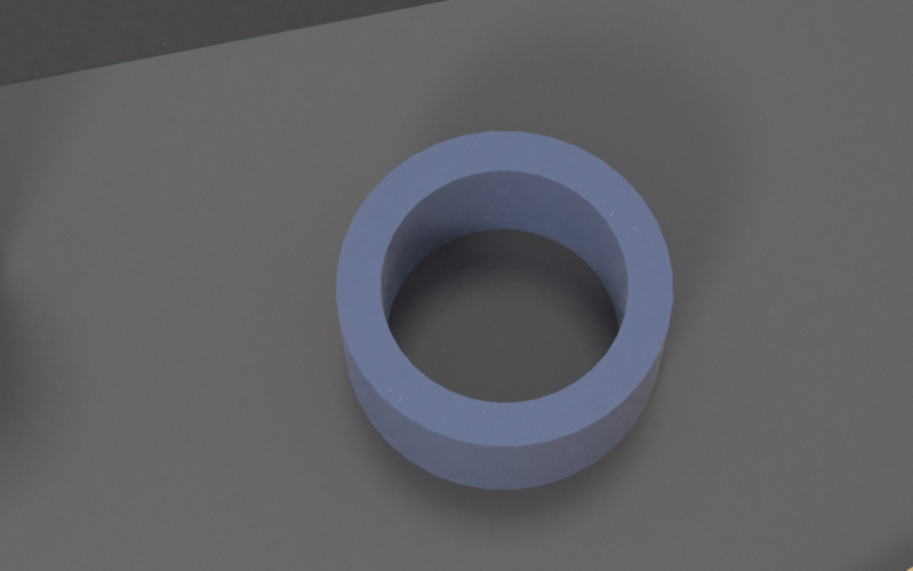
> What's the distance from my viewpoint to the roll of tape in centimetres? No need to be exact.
Its depth is about 71 centimetres.
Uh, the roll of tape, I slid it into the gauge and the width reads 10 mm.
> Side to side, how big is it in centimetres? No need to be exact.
I think there's been a mix-up: it looks like 10 centimetres, not 10 mm.
